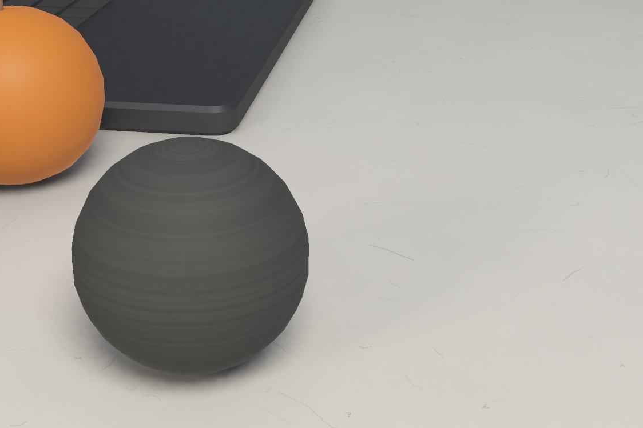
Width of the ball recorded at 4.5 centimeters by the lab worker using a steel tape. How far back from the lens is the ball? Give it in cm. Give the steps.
Physical span ~ 4.5 cm (given)
Edges: (71, 255), (308, 255)
Span in the image = 308 - 71 = 237 px
Focal length ~ 1070 px
Distance = focal length * physical span / span in the image = 1070 * 4.5 / 237 = 20.3 cm
